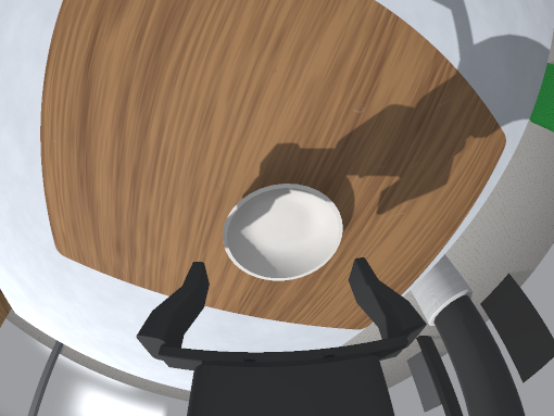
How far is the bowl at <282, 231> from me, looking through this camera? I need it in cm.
17.8 cm

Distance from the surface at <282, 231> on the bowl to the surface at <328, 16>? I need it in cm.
15.8 cm

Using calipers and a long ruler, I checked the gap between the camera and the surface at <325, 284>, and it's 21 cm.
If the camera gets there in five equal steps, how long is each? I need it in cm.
4.2 cm

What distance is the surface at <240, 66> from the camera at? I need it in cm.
11.4 cm

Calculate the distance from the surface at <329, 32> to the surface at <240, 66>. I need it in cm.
5.7 cm

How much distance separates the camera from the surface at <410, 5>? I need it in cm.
9.4 cm

